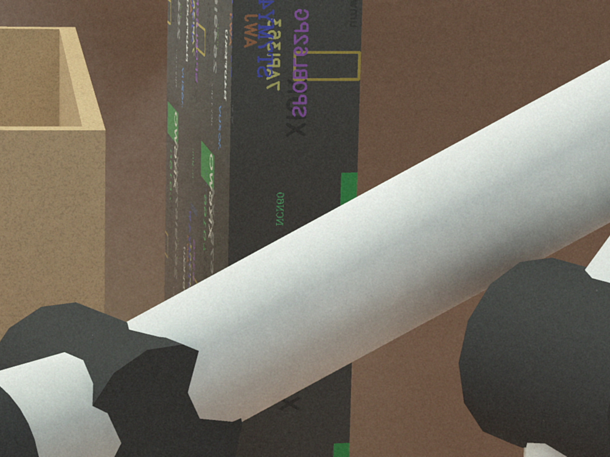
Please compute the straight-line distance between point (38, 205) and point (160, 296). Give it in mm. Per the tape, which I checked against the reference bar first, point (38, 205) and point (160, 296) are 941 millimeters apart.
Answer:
941mm
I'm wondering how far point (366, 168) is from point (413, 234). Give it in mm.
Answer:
Approximately 1747mm
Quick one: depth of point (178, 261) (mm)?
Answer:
Approximately 1362mm
